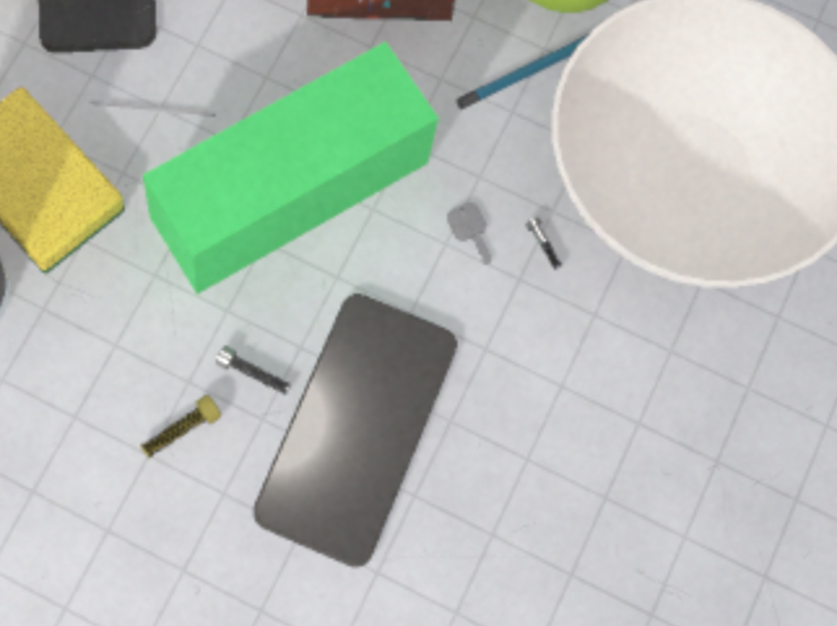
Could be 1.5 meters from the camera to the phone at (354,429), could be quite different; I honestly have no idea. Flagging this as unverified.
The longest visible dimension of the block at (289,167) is 0.164 meters.
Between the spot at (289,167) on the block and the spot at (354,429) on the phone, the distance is 0.15 meters.
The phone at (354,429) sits 0.995 meters from the camera.
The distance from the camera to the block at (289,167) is 0.987 meters.
